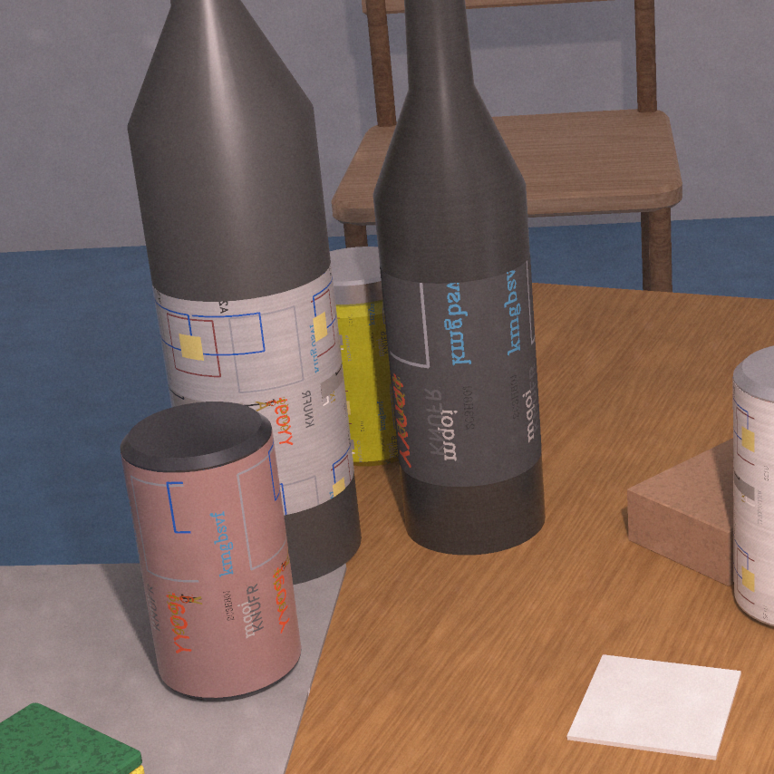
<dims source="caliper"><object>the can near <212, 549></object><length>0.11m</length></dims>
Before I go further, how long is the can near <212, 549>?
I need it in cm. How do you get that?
Actual size ≈ 11.0 cm, as given
So the length is 11.0 cm.
